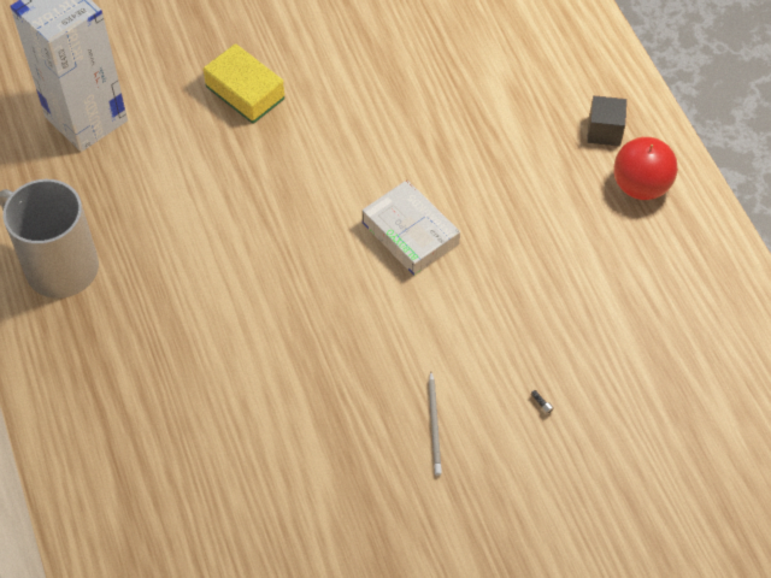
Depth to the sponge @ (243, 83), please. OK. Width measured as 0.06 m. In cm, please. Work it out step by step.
True size = 6.0 cm (from the question)
Edge pixels: (227, 104), (260, 62)
Size in pixels = sqrt((260 - 227)**2 + (104 - 62)**2) = 53 px
Focal length ~ 1430 px
Depth = focal length * true size / size in pixels = 1430 * 6.0 / 53 = 161.9 cm
